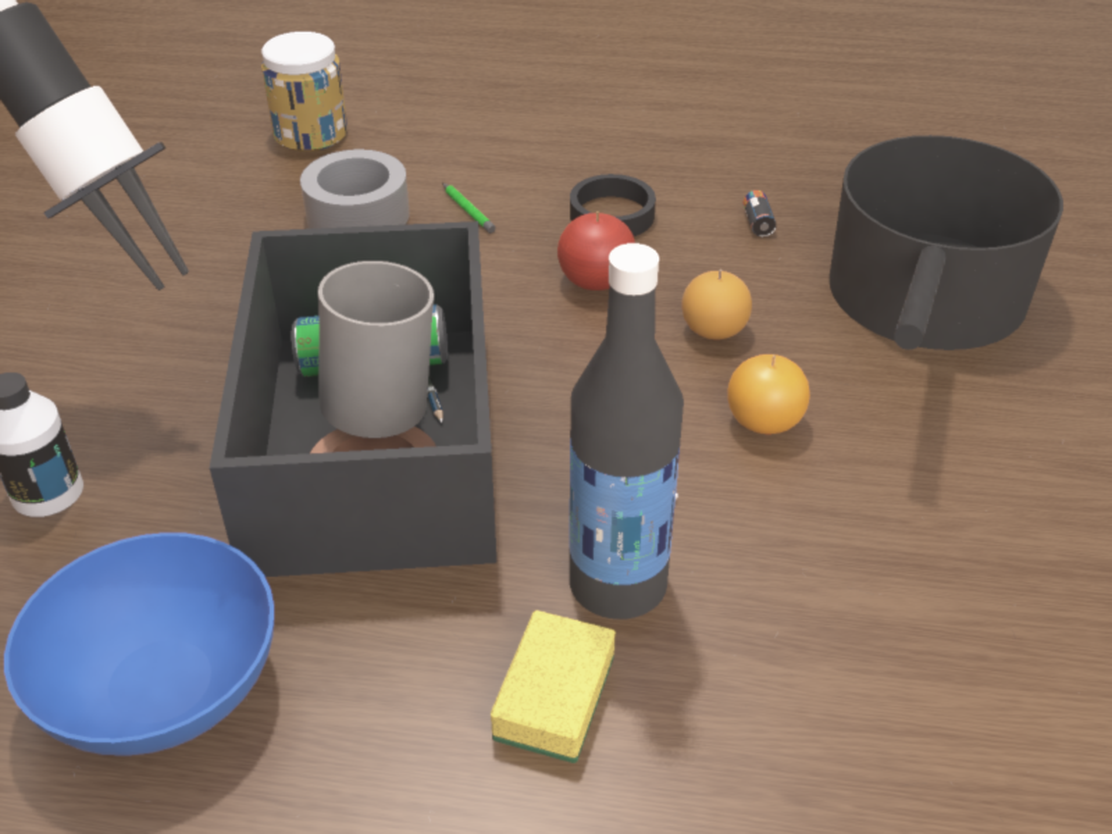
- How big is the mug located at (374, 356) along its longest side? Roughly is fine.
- Approximately 0.14 m.
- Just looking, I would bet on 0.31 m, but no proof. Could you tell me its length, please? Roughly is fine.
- About 0.14 m, I think.
